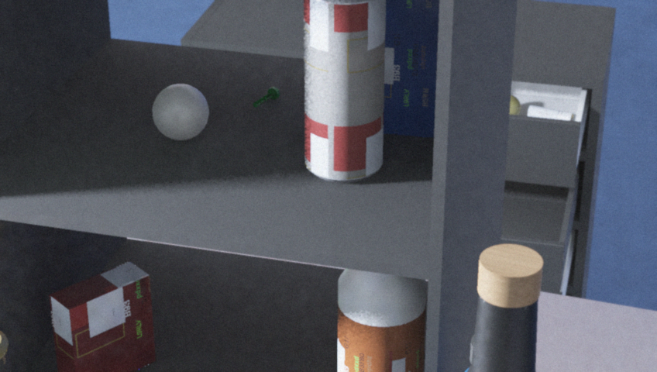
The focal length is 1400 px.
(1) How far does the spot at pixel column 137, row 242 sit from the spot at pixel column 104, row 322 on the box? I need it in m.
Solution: 0.217
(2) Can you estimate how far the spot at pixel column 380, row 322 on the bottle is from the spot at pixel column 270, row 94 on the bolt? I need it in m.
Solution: 0.199
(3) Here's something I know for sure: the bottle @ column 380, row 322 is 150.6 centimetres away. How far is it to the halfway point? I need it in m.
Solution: 0.753
